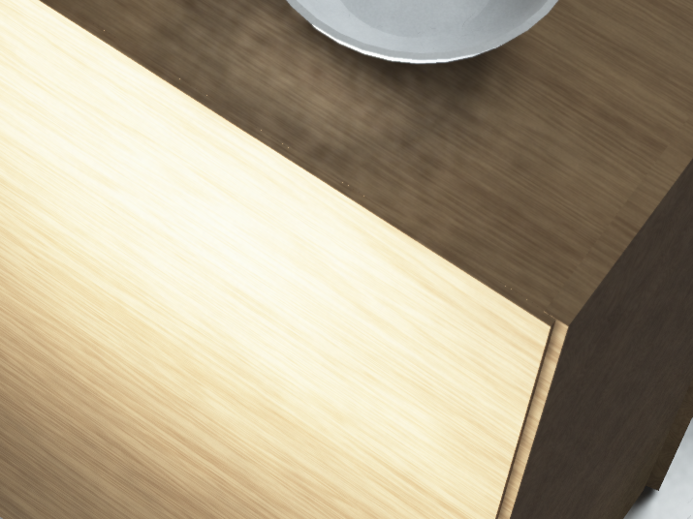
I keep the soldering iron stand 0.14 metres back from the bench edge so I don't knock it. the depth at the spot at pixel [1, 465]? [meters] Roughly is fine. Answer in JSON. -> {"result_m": 1.36}
